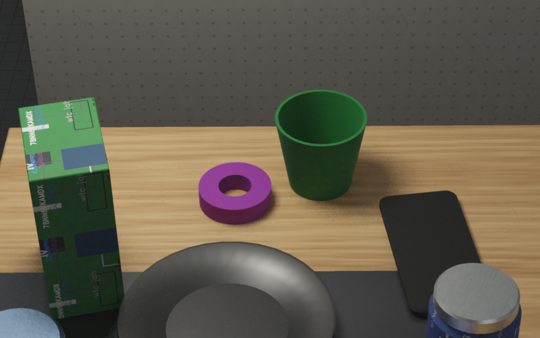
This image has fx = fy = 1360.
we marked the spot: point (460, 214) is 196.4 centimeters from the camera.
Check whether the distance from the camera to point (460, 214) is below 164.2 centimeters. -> no
